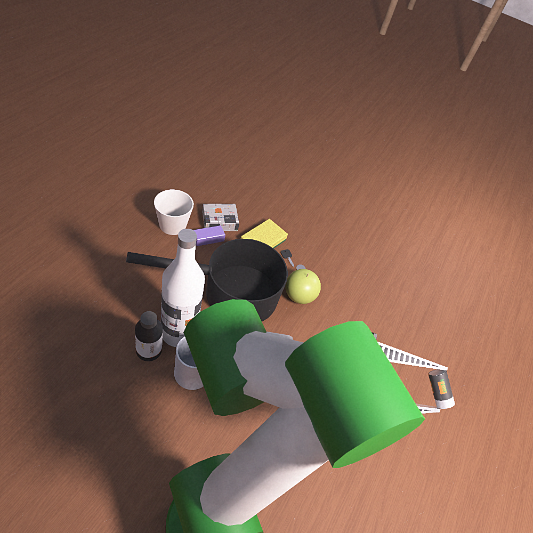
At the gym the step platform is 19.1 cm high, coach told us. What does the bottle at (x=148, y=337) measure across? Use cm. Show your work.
Depth: about 90.4 cm
Endpoints: (135, 336), (162, 336)
Size in pixels = 162 - 135 = 27 px
Focal length: about 490 px
True size = depth * size in pixels / focal length = 90.4 * 27 / 490 = 5.0 cm
